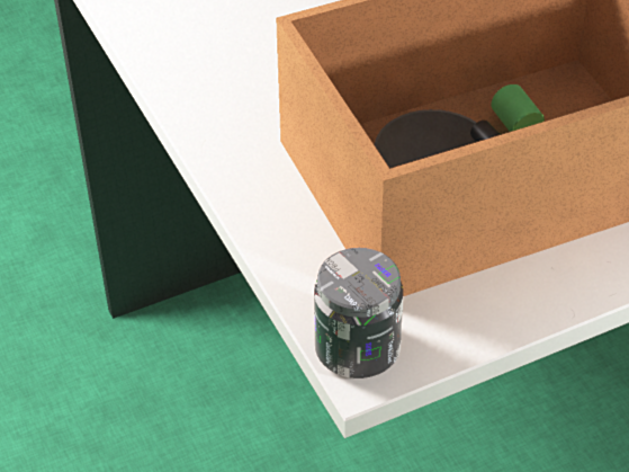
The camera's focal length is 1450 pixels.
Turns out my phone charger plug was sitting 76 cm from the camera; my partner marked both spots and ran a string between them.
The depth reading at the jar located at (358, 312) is 130 cm.
